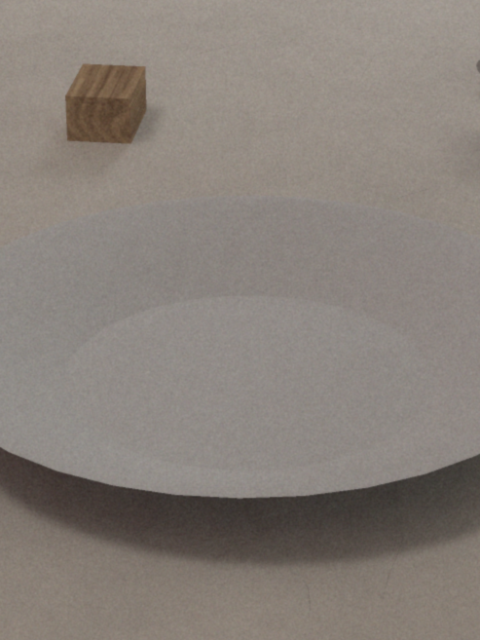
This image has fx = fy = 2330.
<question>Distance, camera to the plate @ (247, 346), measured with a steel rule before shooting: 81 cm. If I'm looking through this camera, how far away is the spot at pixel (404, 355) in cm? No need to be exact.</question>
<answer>Approximately 80 cm.</answer>
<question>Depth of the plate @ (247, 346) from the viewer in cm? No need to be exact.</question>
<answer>81 cm.</answer>
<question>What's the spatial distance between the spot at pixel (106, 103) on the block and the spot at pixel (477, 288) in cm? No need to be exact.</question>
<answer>Approximately 23 cm.</answer>
